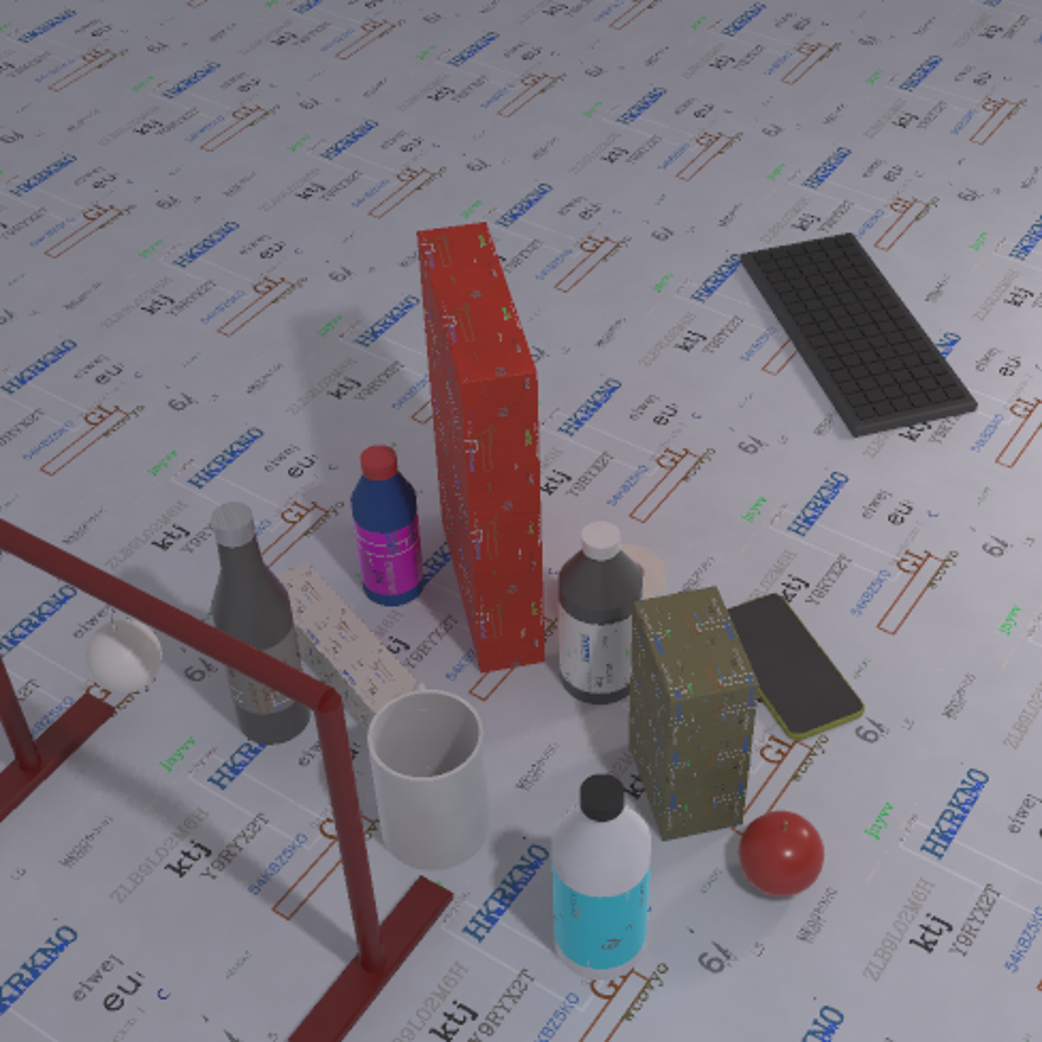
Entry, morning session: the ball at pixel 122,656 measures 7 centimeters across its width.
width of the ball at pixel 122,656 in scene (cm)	7
